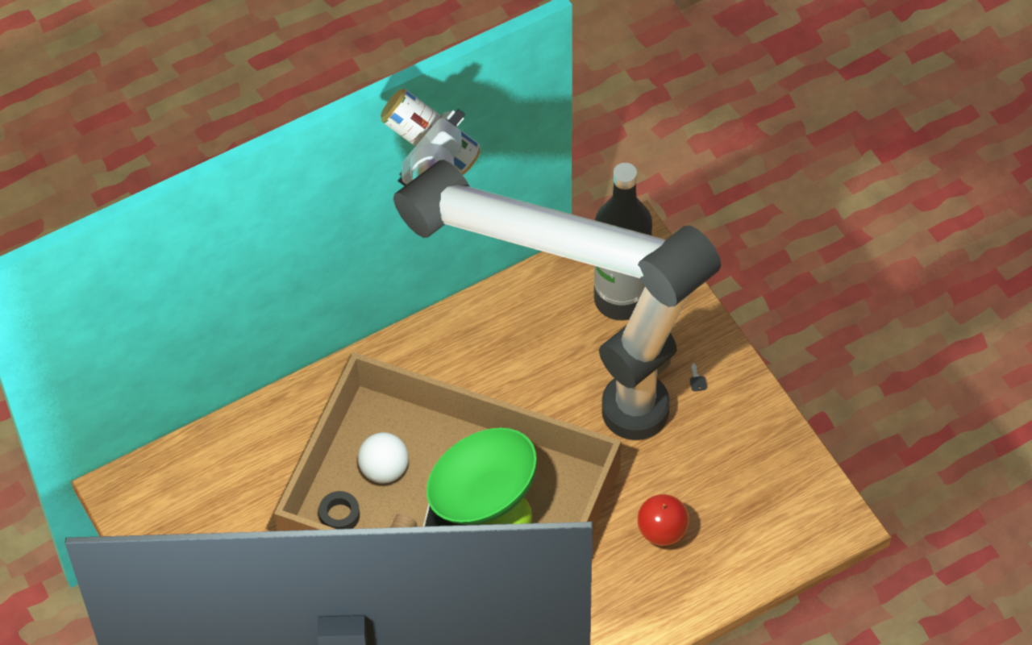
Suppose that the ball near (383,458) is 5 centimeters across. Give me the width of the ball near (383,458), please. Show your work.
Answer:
True size = 5.0 cm (given)
Answer: 5.0 cm
